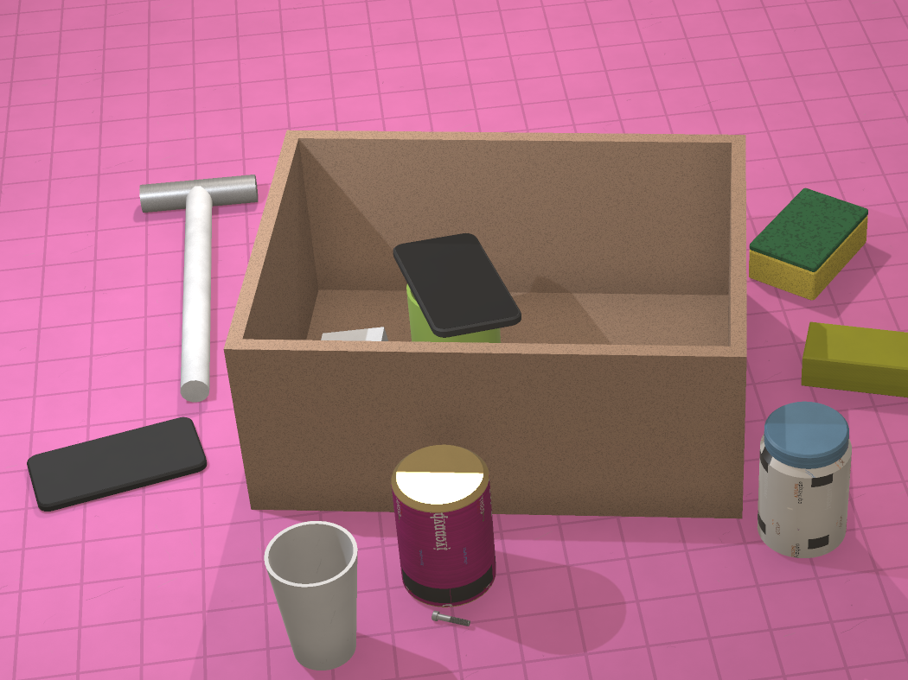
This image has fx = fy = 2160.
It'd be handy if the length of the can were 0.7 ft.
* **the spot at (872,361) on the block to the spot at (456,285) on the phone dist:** 1.2 ft
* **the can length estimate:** 0.4 ft
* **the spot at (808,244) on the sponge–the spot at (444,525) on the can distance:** 1.7 ft
